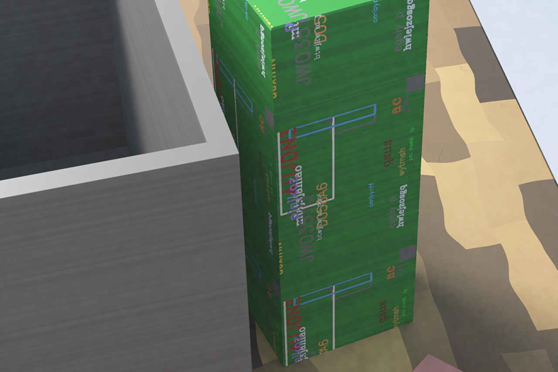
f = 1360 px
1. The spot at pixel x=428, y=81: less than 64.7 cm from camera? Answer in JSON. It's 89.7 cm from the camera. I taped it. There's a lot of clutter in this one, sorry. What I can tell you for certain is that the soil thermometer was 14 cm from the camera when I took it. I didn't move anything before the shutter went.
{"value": false}
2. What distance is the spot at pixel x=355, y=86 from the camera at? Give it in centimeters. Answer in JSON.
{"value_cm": 61.1}
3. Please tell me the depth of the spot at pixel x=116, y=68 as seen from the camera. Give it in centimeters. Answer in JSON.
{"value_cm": 81}
